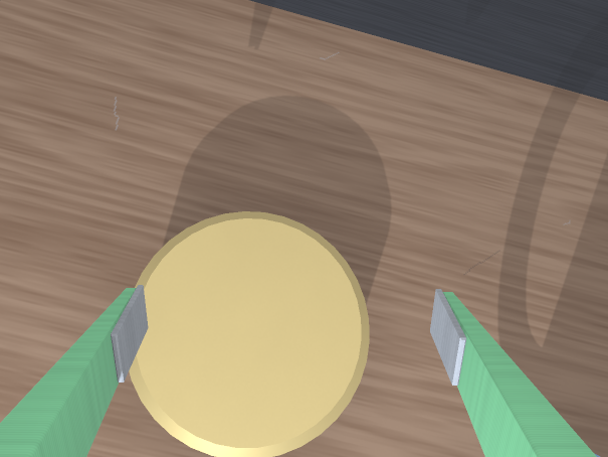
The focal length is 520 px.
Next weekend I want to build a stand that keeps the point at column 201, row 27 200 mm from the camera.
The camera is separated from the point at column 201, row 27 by 247 mm.
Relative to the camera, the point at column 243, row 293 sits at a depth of 179 mm.
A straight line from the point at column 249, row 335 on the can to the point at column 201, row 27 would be 154 mm long.
